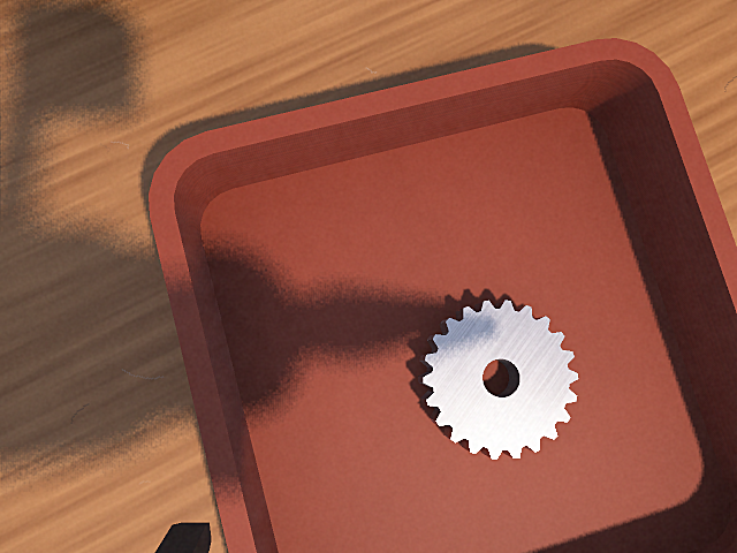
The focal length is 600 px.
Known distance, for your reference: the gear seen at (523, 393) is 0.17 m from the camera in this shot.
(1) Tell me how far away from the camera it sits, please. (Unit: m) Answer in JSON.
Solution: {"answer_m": 0.17}
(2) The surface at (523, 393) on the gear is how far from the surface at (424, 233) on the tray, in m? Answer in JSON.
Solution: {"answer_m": 0.056}
